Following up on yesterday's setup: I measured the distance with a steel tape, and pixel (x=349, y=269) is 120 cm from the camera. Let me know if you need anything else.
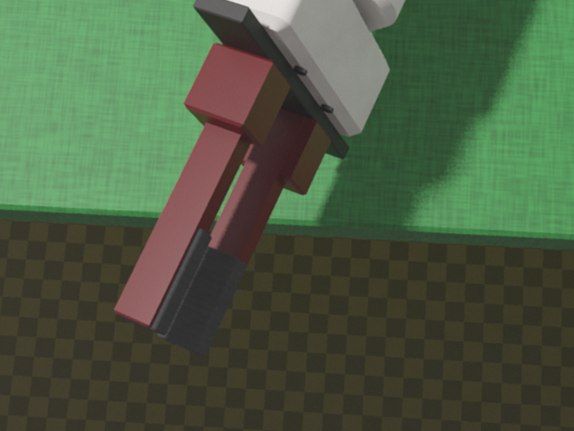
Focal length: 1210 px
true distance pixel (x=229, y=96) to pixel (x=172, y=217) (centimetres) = 3.6
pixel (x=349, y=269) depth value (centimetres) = 120
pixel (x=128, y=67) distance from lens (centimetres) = 43.9
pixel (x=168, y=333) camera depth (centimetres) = 35.5
